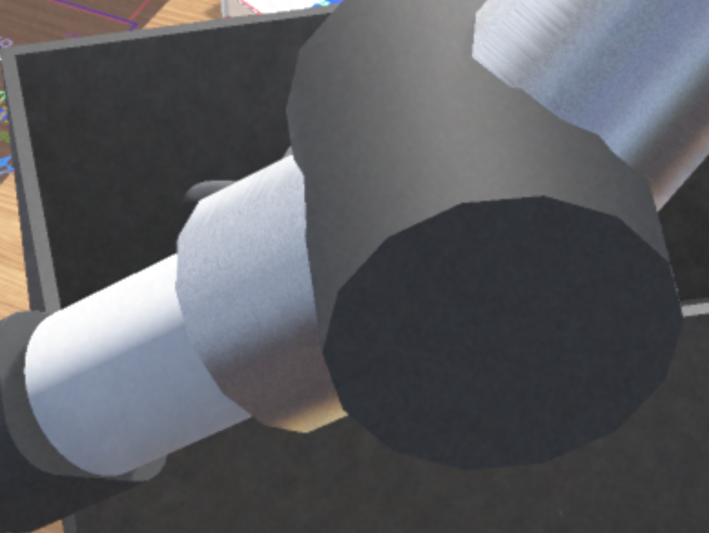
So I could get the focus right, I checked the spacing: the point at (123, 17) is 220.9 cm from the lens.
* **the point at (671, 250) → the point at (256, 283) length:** 54.6 cm
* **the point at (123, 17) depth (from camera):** 220.9 cm
